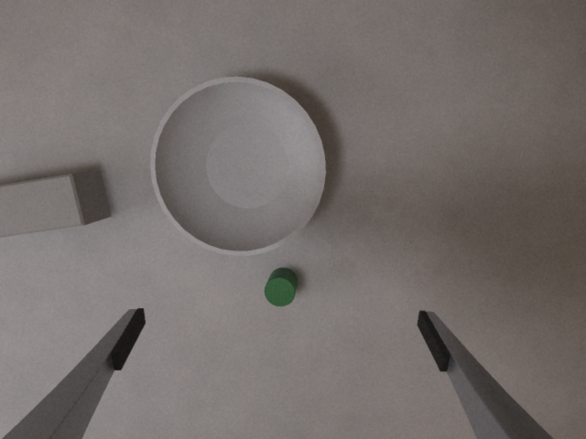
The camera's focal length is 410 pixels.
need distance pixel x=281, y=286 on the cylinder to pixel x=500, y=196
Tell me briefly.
15.5 centimeters
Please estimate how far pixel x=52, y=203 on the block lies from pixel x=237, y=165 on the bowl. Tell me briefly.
My estimate is 11.9 centimeters.
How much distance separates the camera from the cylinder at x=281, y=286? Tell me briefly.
That's 26.9 centimeters.
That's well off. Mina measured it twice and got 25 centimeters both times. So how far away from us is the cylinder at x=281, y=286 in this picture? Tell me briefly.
According to the information above, 25 centimeters.
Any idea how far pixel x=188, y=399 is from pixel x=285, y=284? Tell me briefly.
12.2 centimeters
